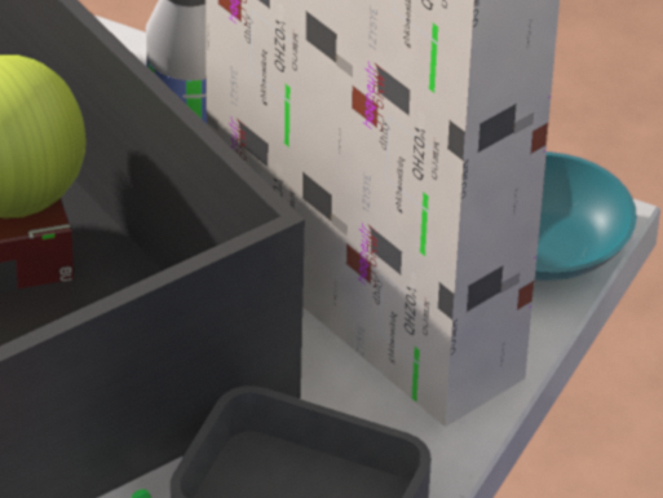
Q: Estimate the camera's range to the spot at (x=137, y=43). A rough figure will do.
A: 1.8 m.
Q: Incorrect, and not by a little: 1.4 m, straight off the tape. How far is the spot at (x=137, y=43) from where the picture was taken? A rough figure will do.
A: 1.4 m.
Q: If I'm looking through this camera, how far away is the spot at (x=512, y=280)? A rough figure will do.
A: 1.2 m.
